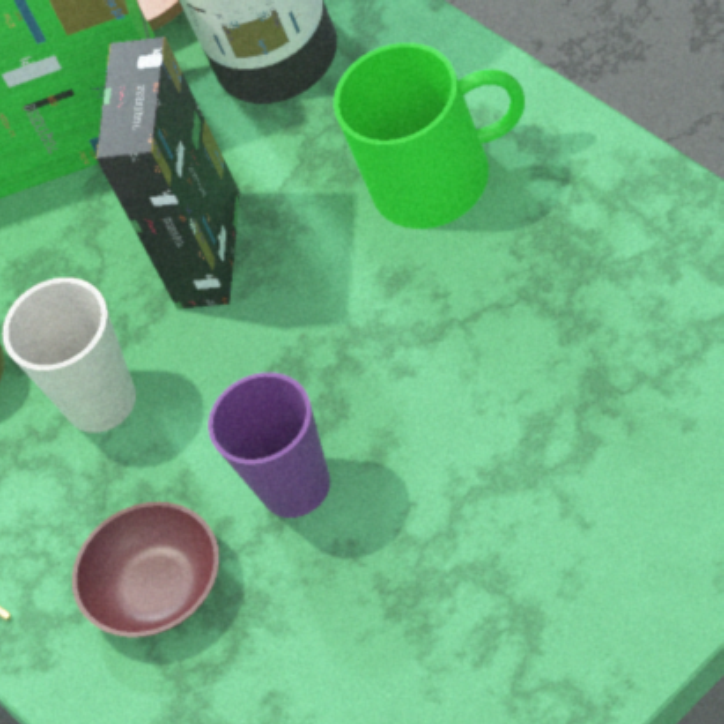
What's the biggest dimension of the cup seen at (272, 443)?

0.09 m

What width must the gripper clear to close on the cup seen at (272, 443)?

0.06 m

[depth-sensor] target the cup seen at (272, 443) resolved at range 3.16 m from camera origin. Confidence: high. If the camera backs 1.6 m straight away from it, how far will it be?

4.76 m

